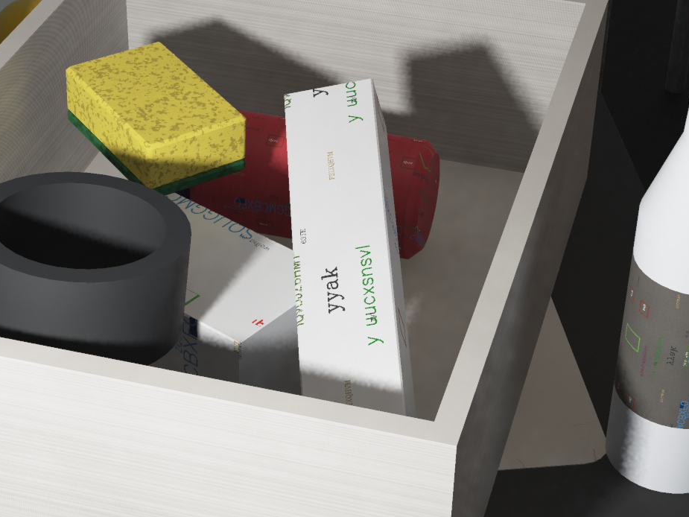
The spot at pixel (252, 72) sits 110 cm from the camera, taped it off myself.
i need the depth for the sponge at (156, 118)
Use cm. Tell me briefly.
90.8 cm.
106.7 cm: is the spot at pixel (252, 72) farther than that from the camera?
yes
